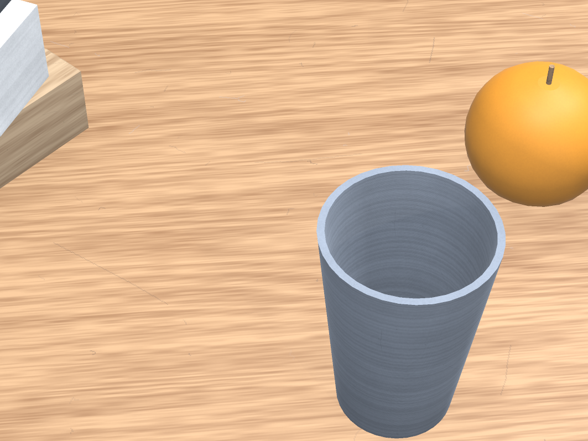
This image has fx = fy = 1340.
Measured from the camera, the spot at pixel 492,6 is 759 mm away.
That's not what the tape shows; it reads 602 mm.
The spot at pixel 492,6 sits 602 mm from the camera.
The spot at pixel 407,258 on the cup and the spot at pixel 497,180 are 72 mm apart.
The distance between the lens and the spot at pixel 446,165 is 533 mm.
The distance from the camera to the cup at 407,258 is 441 mm.
